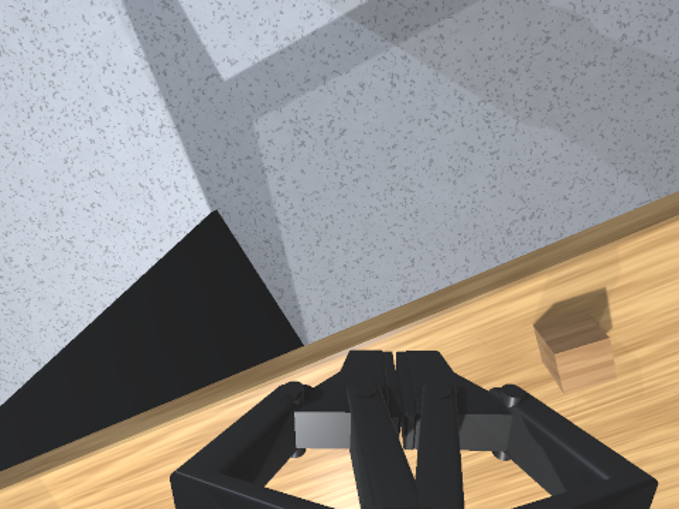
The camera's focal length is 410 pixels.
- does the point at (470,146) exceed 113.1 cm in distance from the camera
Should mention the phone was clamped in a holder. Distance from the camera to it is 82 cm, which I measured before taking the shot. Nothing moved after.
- No.
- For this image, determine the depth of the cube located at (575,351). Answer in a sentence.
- It's 16.9 cm away.
